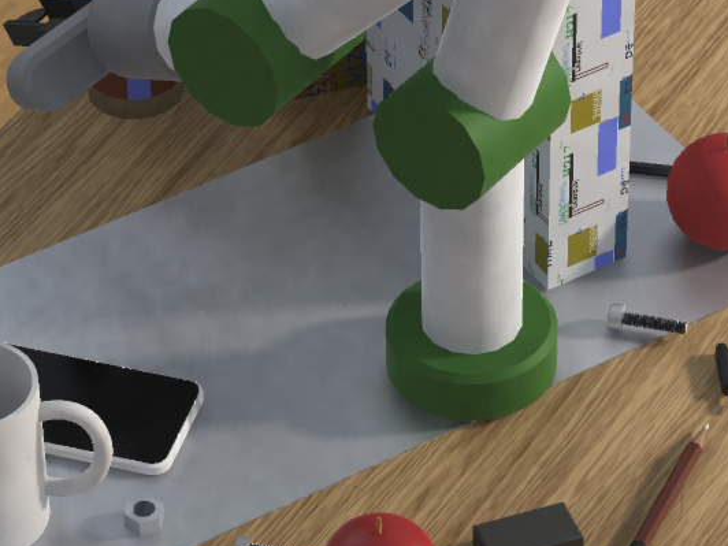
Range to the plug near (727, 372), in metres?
2.33 meters
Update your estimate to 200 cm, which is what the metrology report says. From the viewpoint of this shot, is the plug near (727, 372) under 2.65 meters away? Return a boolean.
true
